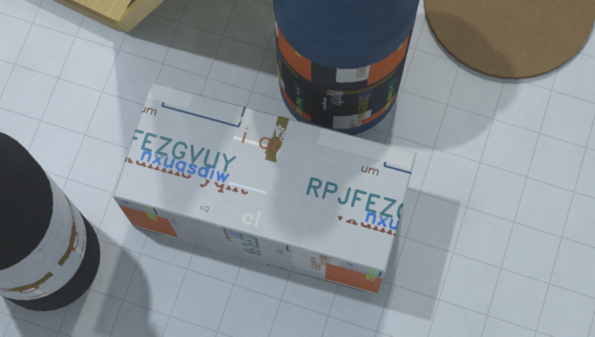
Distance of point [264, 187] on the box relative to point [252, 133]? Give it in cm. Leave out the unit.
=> 2.9
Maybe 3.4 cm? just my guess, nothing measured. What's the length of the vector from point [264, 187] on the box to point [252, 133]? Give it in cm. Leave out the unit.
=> 2.9
